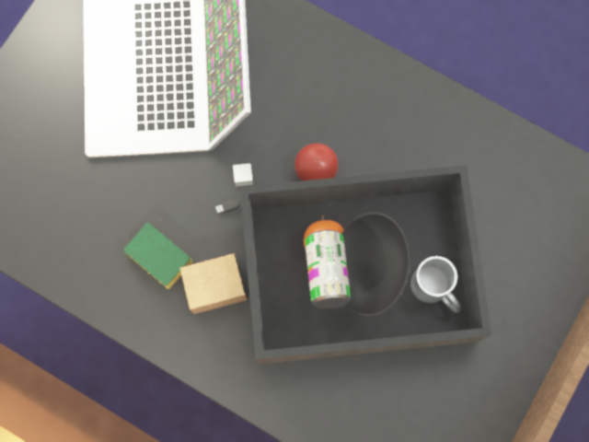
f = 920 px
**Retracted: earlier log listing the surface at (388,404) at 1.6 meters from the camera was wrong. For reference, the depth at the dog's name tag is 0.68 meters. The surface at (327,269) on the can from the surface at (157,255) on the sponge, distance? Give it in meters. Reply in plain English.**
About 0.33 meters.

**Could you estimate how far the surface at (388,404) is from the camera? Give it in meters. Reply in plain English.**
Approximately 1.65 meters.

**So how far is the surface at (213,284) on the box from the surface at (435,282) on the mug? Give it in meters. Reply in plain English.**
Around 0.41 meters, point to point.

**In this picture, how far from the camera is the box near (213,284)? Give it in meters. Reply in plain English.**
Roughly 1.63 meters.

